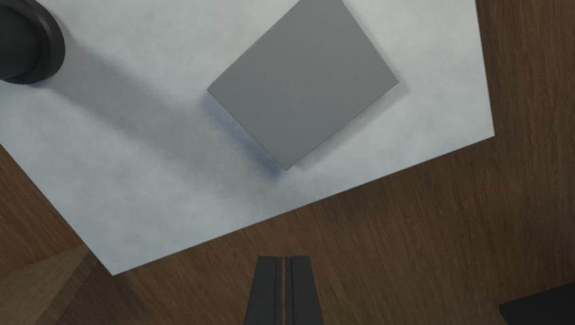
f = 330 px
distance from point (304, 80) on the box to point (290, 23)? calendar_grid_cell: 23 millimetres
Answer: about 56 millimetres
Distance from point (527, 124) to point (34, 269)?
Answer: about 2123 millimetres
